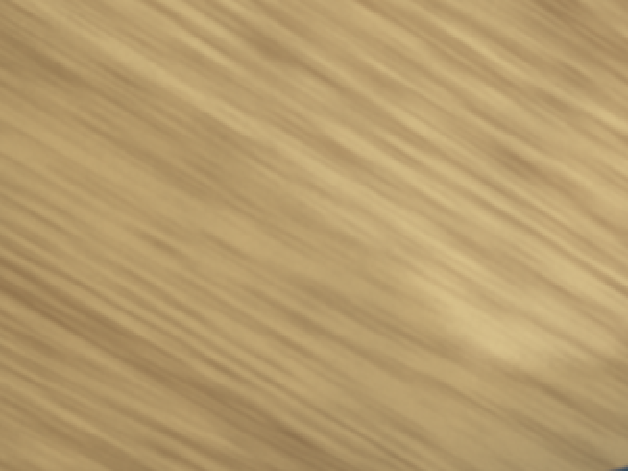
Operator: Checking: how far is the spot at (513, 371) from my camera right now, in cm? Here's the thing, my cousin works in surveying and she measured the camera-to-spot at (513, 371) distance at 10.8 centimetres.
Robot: 10.8 cm.
